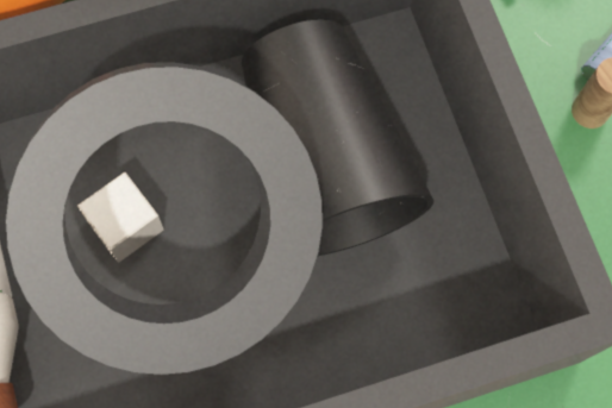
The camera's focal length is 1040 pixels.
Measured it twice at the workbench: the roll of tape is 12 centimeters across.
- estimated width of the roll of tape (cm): 12
